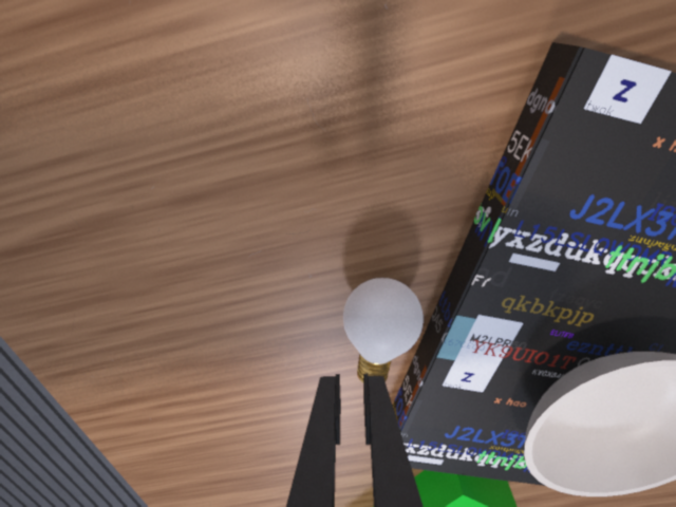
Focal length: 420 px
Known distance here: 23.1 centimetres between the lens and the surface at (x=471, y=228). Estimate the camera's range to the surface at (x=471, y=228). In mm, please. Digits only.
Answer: 231
